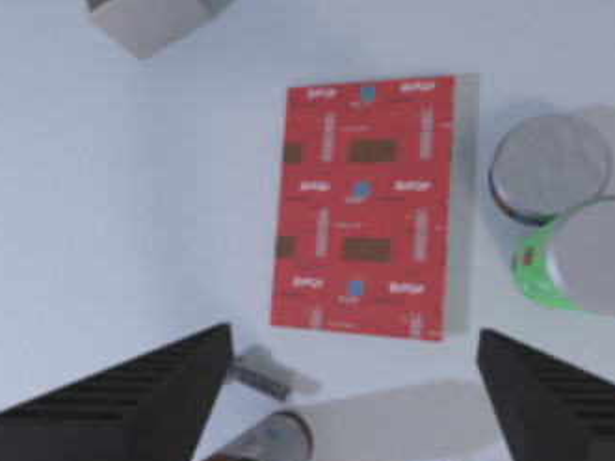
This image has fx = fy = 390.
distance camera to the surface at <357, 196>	35.4 cm.
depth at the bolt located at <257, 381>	35.5 cm.
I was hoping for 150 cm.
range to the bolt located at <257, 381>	35.5 cm.
